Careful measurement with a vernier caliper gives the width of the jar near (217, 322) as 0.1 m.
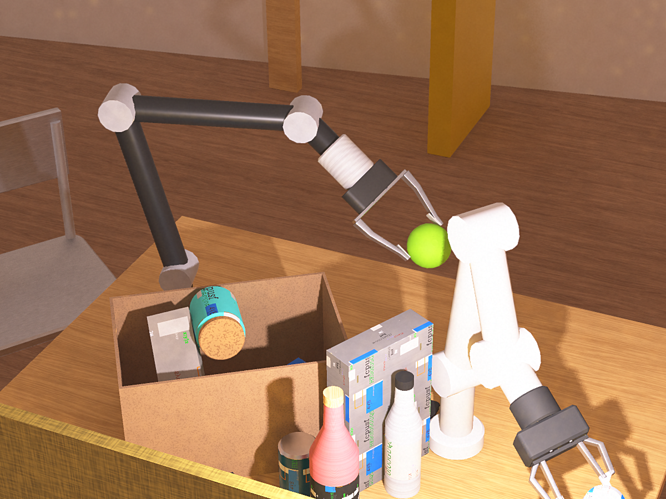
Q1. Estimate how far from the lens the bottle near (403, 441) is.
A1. 2.69 m

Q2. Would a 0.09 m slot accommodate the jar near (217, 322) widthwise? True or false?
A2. false

